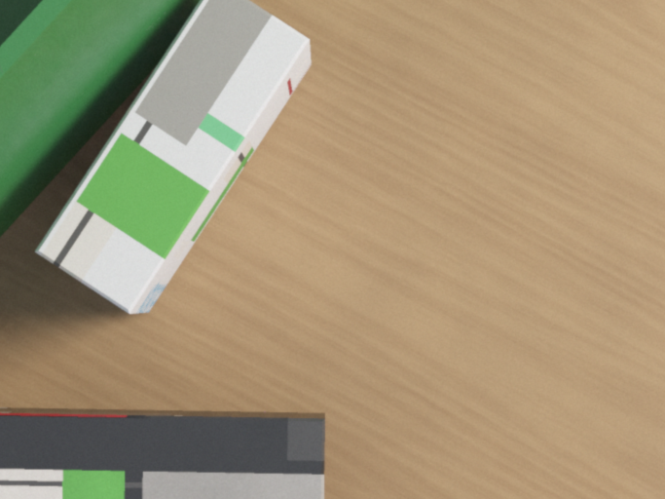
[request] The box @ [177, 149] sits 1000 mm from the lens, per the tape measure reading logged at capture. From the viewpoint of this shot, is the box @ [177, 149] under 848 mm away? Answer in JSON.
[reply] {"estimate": false}
